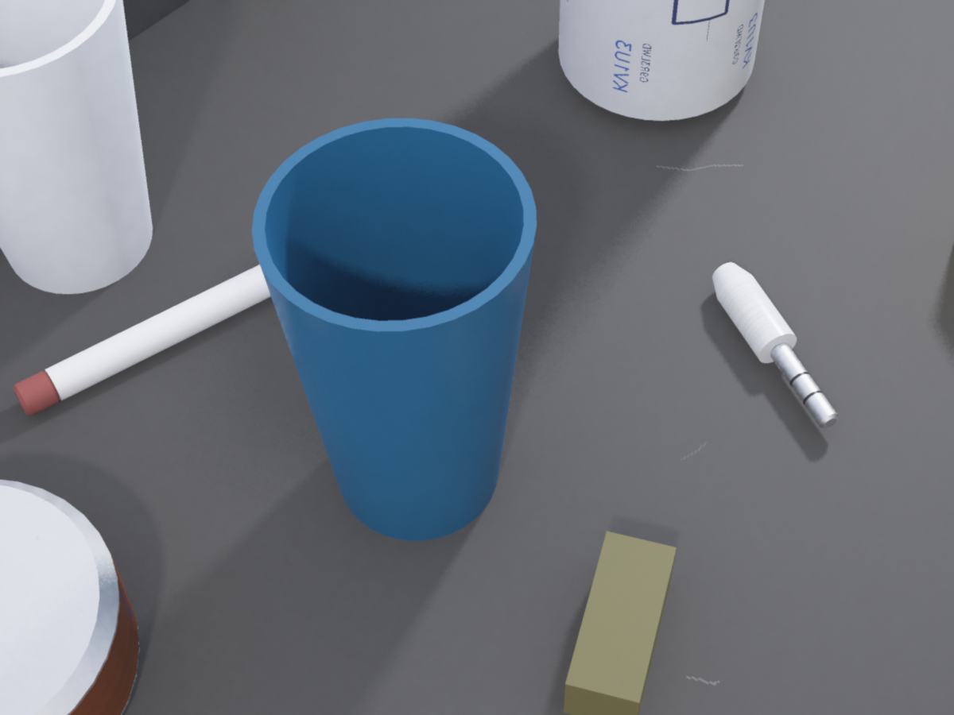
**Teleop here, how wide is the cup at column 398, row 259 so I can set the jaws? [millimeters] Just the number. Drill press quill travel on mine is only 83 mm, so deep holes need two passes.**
61

